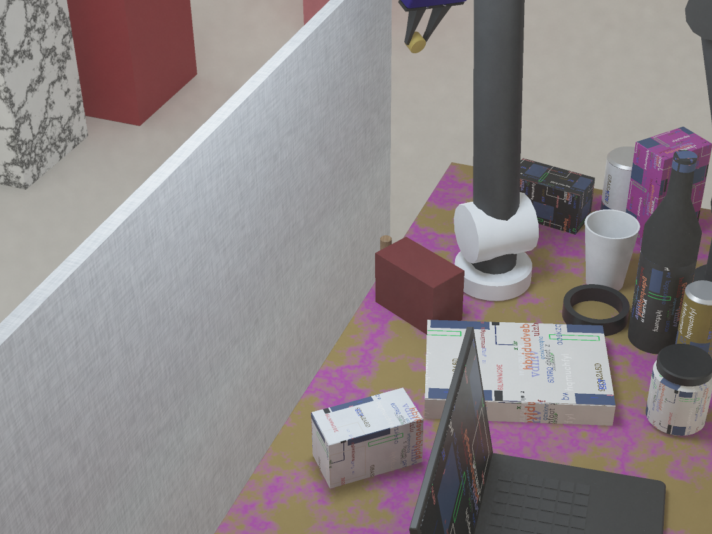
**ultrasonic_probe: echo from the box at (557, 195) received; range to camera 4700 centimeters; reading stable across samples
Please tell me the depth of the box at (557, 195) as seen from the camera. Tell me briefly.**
That 4700 centimeters doesn't fit this picture. I'd estimate 193 centimeters.

